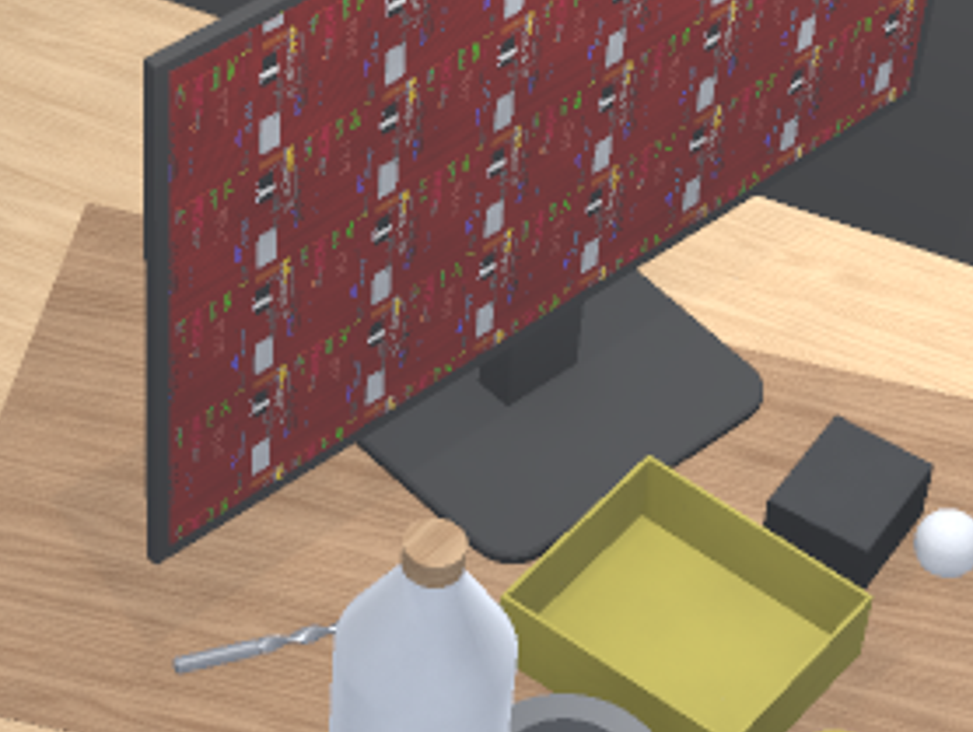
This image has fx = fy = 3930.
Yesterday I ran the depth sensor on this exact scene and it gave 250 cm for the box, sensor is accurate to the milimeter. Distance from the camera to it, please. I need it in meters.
2.5 meters.
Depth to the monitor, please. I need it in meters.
2.34 meters.
